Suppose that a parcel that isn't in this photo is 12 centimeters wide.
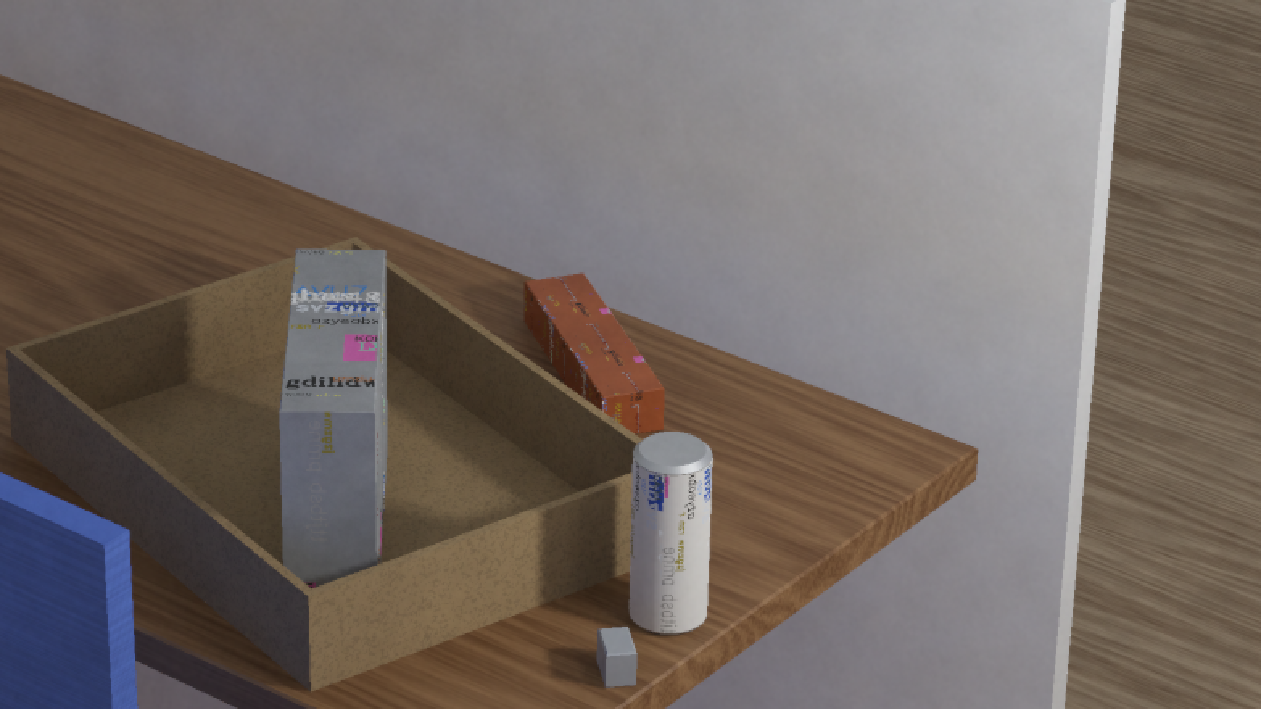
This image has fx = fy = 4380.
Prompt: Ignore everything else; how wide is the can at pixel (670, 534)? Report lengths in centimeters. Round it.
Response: approx. 5 centimeters

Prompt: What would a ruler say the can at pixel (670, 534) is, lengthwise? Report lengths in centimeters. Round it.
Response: approx. 14 centimeters

